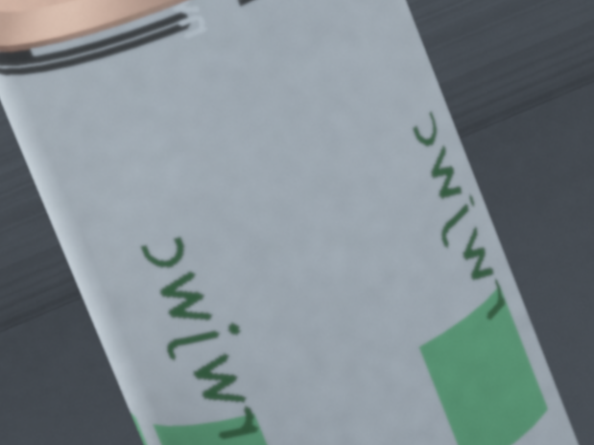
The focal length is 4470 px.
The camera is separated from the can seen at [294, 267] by 69.2 cm.
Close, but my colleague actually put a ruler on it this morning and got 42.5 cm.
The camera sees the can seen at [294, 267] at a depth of 42.5 cm.
